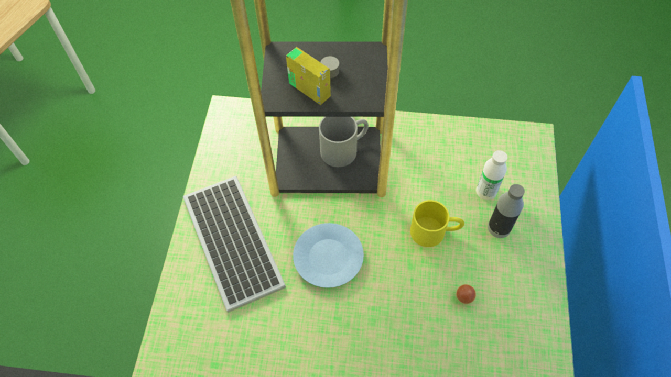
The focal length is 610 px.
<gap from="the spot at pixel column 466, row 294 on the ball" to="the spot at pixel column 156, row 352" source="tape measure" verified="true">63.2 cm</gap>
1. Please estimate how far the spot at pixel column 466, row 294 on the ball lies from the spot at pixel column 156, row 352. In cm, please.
63.2 cm
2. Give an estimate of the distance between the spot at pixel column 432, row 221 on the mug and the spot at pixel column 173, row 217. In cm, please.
109 cm
